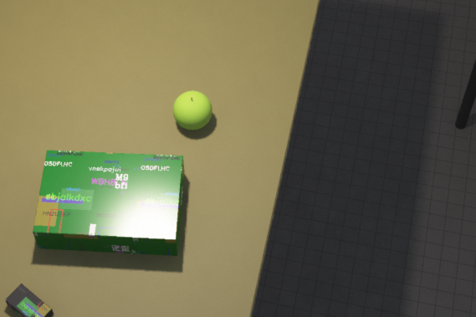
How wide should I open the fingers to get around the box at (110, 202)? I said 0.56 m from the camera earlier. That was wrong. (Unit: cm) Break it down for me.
Distance from the camera ~ 169.4 cm
Endpoints: (106, 252), (111, 153)
Size in pixels = sqrt((111 - 106)**2 + (252 - 153)**2) = 99 px
Focal length ~ 1020 px
True size = distance from the camera * size in pixels / focal length = 169.4 * 99 / 1020 = 16.4 cm
